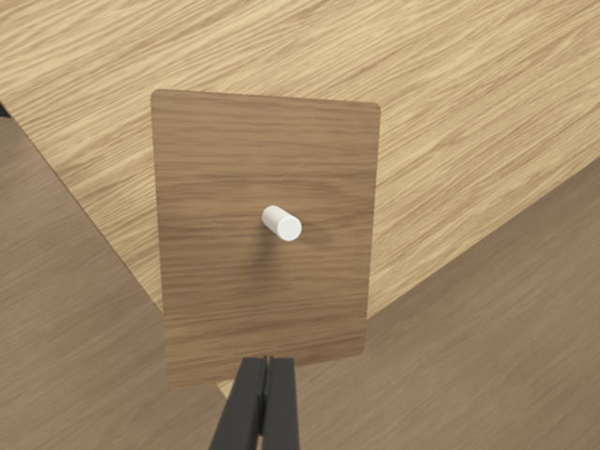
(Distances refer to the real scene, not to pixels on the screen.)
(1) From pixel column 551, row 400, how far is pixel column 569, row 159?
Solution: 1958 mm
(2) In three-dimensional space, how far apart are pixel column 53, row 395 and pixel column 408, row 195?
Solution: 1225 mm
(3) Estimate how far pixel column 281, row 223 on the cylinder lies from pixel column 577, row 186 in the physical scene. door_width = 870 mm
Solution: 1837 mm
